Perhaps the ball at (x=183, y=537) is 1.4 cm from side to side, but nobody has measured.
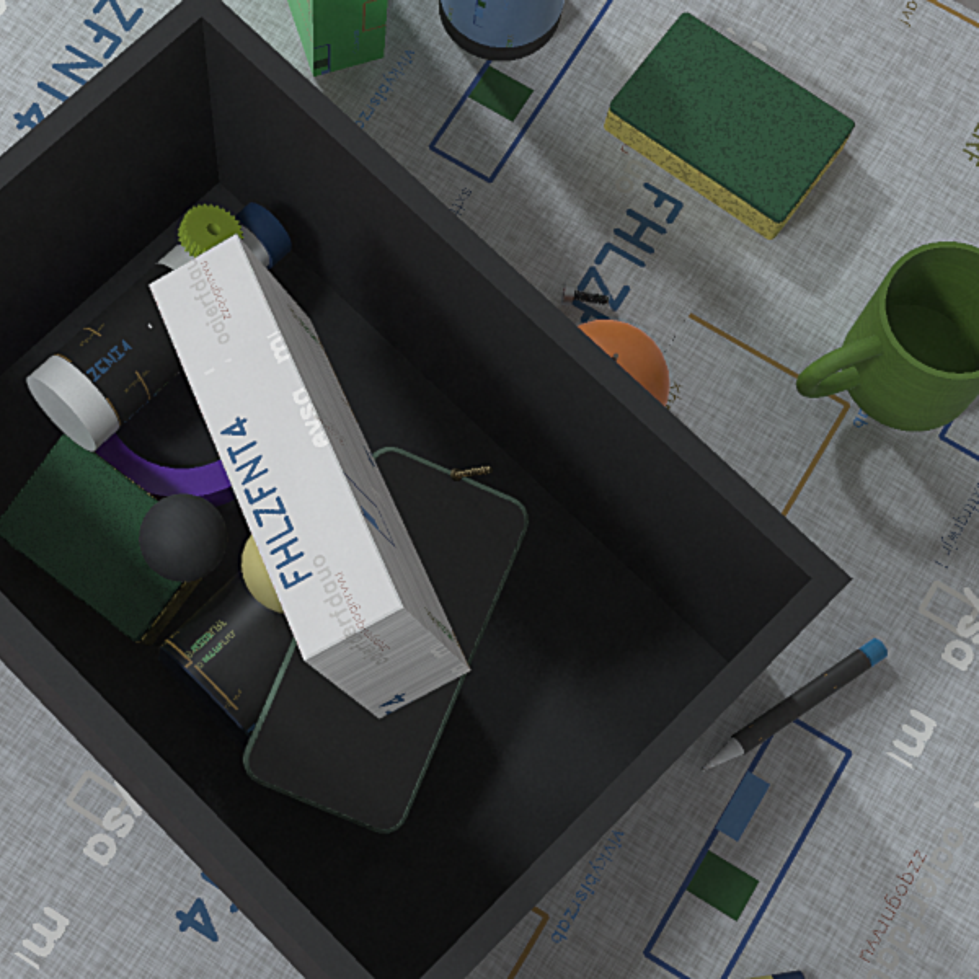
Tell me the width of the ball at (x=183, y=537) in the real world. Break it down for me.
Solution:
Distance ≈ 92.1 cm
Endpoints: (139, 538), (225, 538)
Apparent span = 225 - 139 = 86 px
Focal length ≈ 2070 px
Physical span = distance × apparent span / focal length = 92.1 × 86 / 2070 = 3.8 cm
